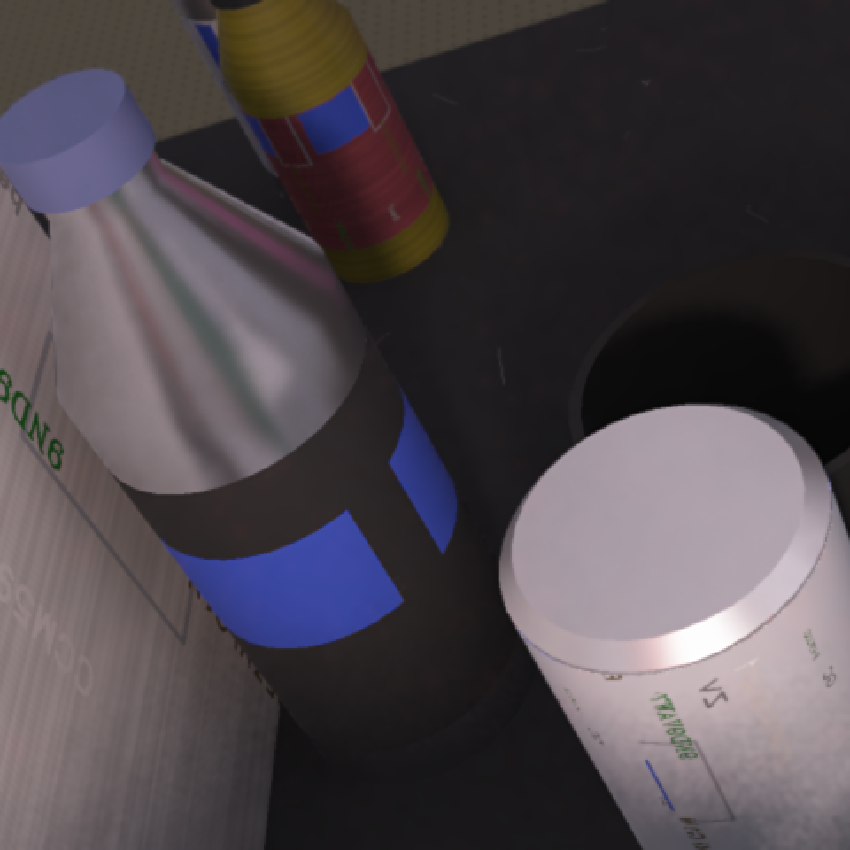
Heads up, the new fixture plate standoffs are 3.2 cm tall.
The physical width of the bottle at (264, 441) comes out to 6.4 cm.
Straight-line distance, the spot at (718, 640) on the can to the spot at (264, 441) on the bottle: 12.3 cm.
